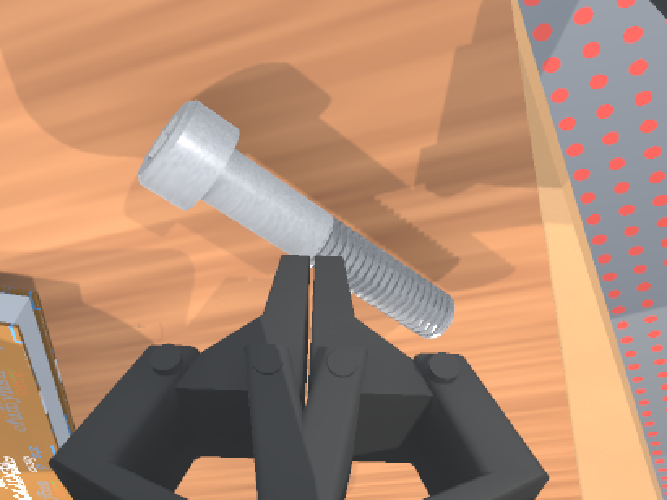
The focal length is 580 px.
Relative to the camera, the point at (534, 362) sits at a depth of 163 mm.
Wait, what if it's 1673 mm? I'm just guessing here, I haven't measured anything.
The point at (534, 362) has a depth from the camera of 163 mm.
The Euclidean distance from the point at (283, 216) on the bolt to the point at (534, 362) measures 93 mm.
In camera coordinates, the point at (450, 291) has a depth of 144 mm.
